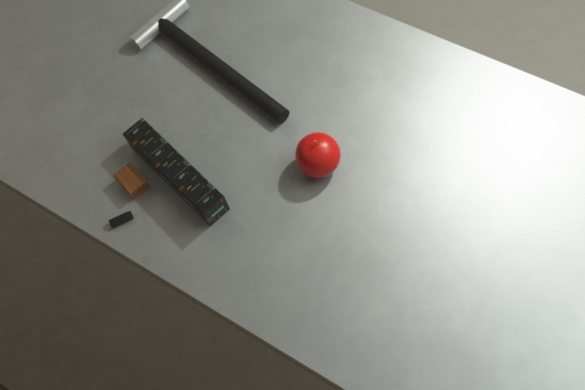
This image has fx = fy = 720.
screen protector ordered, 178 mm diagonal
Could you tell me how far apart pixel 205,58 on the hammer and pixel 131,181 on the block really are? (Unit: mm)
232 mm

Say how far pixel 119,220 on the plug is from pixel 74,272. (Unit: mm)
736 mm

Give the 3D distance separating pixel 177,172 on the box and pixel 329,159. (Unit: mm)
217 mm

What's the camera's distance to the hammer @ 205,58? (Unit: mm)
1129 mm

